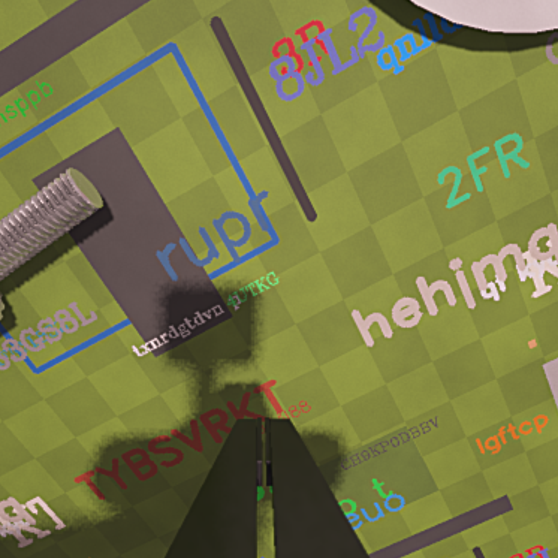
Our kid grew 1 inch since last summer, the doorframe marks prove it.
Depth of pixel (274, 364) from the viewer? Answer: 9 inches.
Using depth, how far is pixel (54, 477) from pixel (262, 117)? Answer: 9 inches.
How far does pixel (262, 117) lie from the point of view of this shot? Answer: 8 inches.
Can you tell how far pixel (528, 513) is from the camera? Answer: 11 inches.
